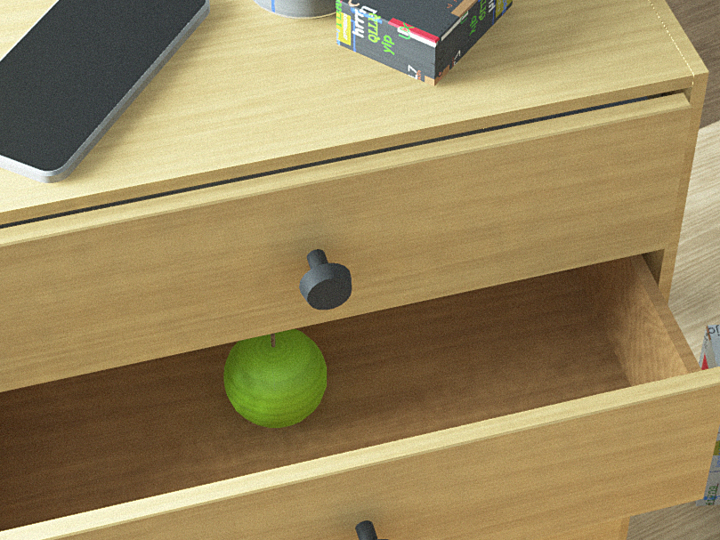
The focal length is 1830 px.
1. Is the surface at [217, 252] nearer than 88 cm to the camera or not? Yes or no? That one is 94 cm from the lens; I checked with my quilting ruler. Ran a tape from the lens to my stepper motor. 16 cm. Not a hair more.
no
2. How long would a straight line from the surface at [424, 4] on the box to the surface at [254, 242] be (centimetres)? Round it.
approx. 15 cm
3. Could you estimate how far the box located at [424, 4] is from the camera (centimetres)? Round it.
approx. 95 cm
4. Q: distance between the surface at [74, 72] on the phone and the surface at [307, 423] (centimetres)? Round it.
approx. 28 cm
